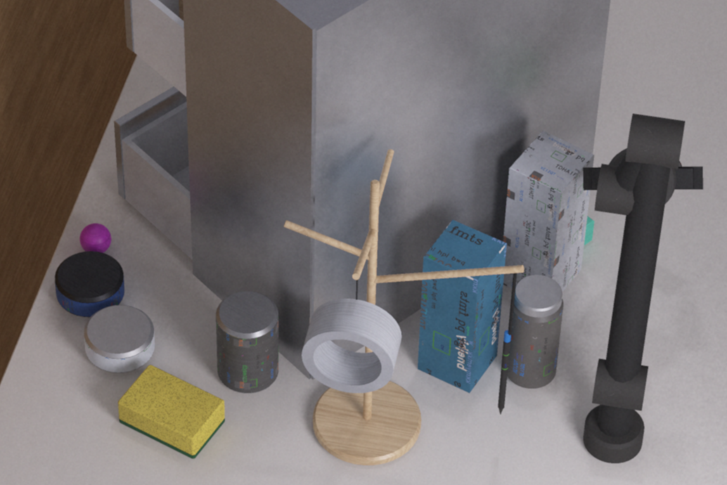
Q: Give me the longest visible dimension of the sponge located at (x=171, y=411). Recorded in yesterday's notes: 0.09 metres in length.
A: 0.09 metres.
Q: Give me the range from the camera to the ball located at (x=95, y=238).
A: Around 2.77 metres.
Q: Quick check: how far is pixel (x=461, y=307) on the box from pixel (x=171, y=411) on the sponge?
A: Around 0.28 metres.
